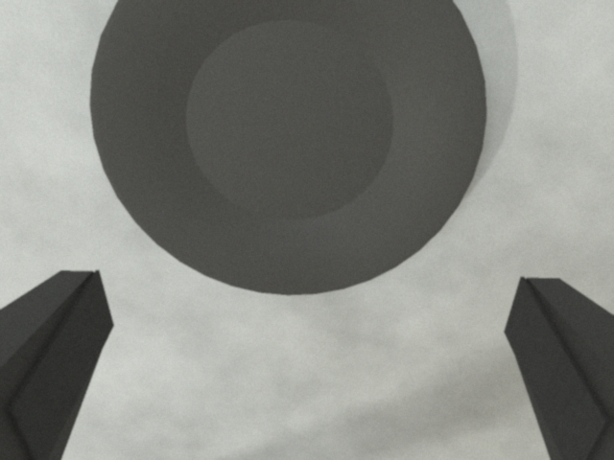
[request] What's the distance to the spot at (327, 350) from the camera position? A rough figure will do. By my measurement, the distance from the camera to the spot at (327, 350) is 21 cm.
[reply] 21 cm.
